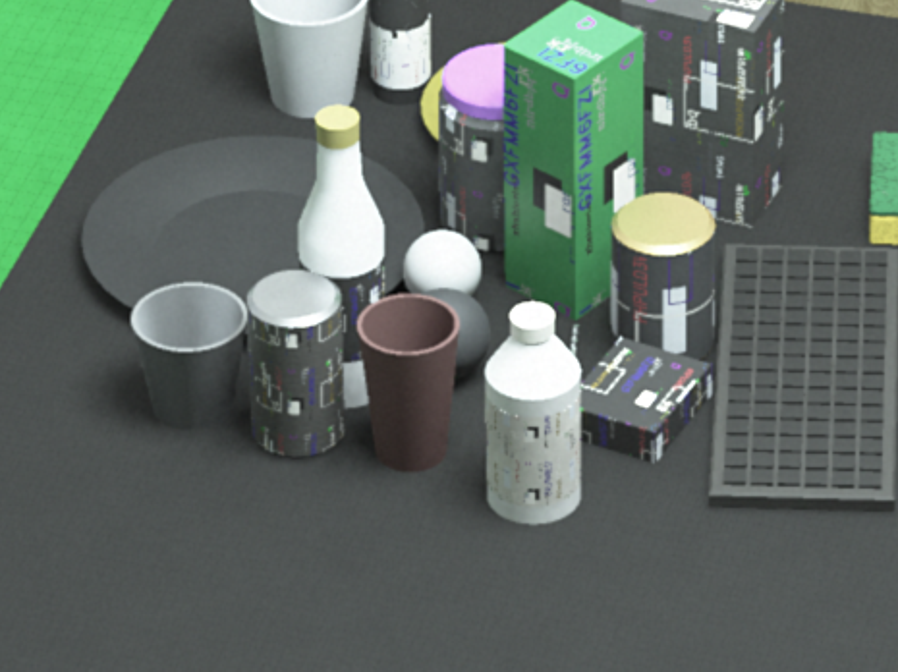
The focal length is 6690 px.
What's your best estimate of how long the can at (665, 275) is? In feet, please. 0.4 ft
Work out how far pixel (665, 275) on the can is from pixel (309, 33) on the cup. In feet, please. 1.3 ft
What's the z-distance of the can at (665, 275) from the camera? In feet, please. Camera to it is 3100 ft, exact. That 3100 ft doesn't fit this picture. I'd estimate 15.6 ft.
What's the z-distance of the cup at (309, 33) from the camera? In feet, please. 16.5 ft
